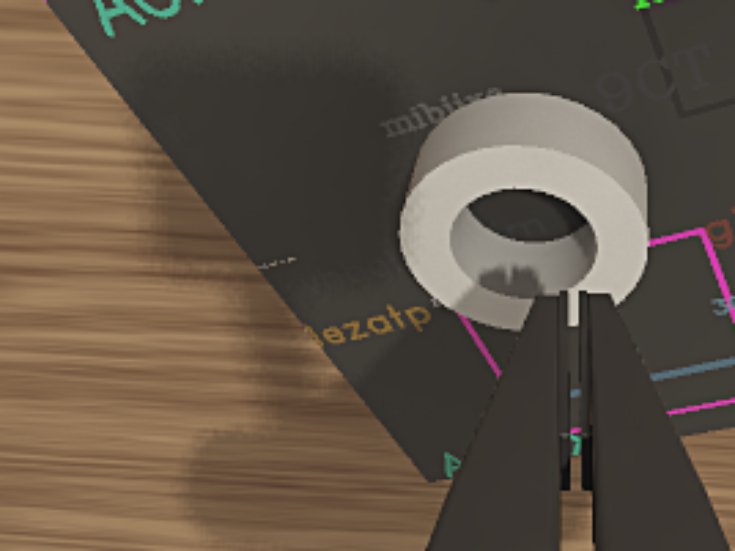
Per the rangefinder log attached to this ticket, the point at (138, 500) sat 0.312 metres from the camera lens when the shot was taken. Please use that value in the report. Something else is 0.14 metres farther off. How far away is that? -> Going by the figure you gave, it's 0.452 metres.
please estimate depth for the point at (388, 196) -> The depth is 0.179 metres.
